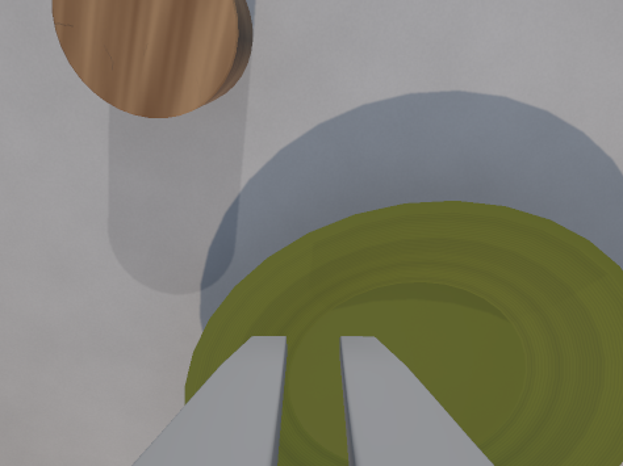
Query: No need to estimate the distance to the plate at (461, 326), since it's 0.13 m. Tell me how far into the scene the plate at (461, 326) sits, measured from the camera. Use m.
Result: 0.13 m.
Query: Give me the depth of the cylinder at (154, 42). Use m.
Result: Around 0.079 m.
